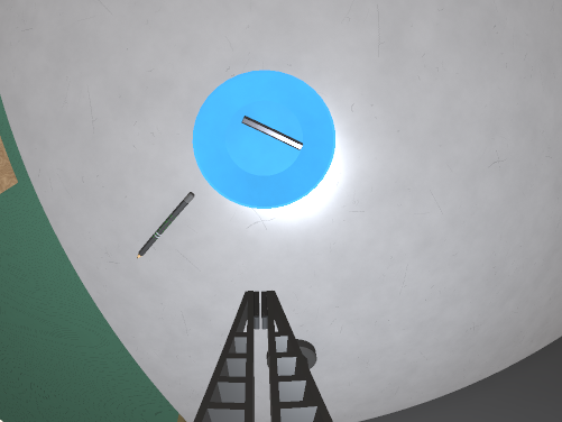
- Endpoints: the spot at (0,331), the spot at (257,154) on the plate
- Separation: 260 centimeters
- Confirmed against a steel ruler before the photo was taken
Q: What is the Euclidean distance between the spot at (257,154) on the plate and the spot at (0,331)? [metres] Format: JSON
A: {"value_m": 2.6}
